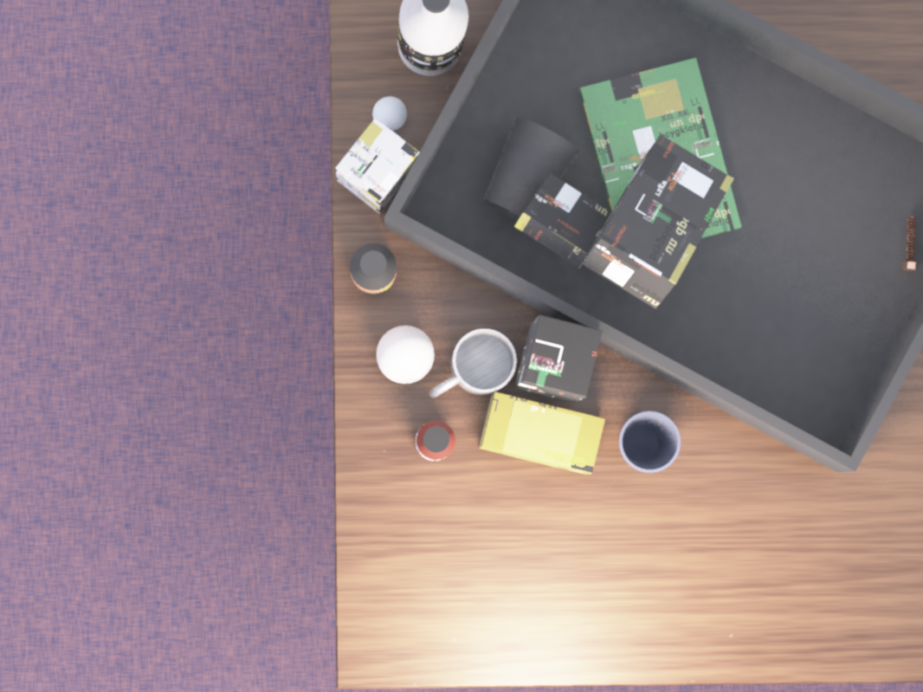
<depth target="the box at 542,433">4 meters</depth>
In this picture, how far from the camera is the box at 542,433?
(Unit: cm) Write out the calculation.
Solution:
Depth = 400.0 cm (given)
No estimate is needed, so the answer is 400.0 cm.
